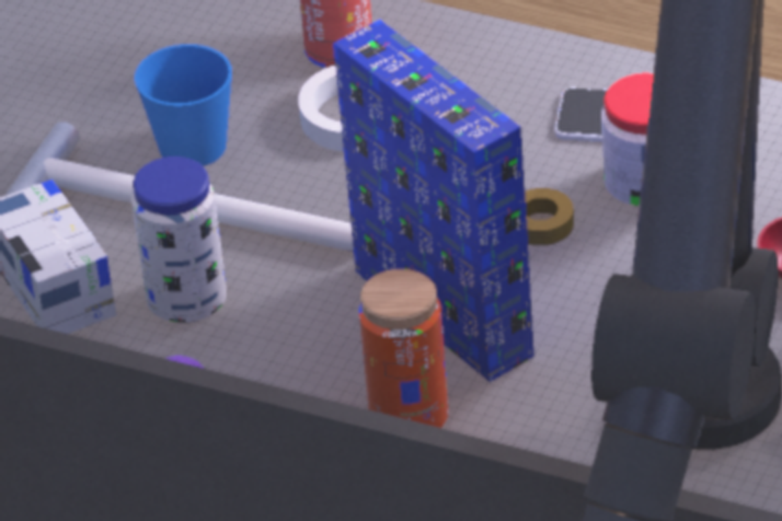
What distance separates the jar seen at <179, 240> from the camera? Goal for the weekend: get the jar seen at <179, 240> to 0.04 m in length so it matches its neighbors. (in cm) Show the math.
Actual size ≈ 15.1 cm
Opposite edges: (167, 157), (188, 321)
Apparent size = √((188 − 167)² + (321 − 157)²) = 165 px
Focal length ≈ 4010 px
Distance from the camera = focal length × actual size ÷ apparent size = 4010 × 15.1 ÷ 165 = 367.0 cm
